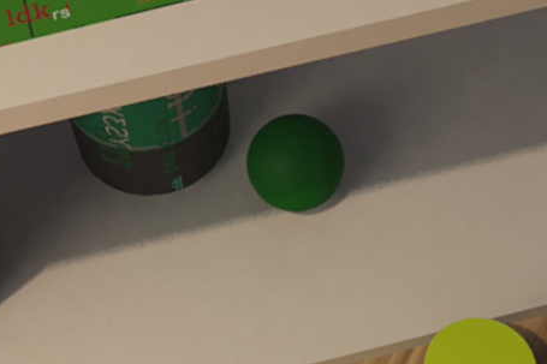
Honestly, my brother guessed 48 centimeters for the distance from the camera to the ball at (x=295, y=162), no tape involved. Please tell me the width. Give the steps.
Distance from the camera ~ 50.9 cm
Edge pixels: (247, 163), (344, 163)
Size in pixels = 344 - 247 = 97 px
Focal length ~ 1280 px
True size = distance from the camera * size in pixels / focal length = 50.9 * 97 / 1280 = 3.9 cm
